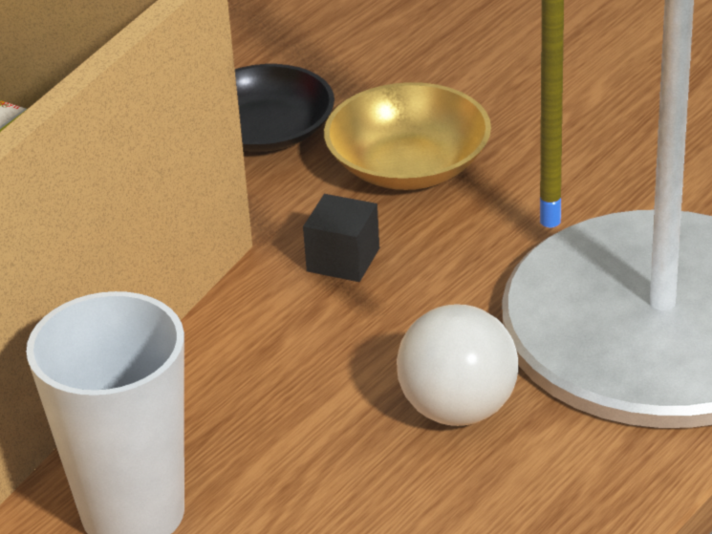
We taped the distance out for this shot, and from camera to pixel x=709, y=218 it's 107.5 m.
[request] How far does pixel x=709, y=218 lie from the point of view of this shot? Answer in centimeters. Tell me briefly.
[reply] That 107.5 m doesn't fit this picture. I'd estimate 107.5 centimeters.
